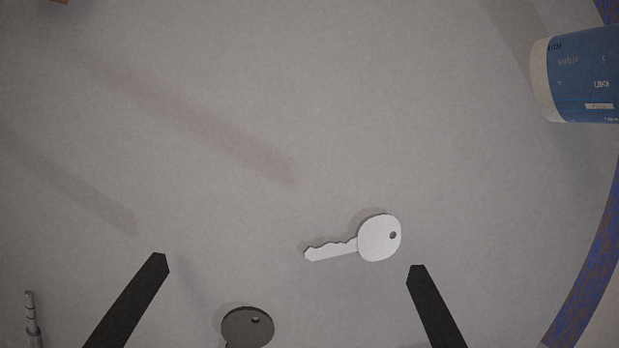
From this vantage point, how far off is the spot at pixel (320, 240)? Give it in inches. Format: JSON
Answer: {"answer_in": 4.9}
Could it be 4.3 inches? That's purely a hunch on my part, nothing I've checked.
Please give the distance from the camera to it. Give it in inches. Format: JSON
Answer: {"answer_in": 4.9}
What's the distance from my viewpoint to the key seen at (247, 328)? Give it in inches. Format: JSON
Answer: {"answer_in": 4.7}
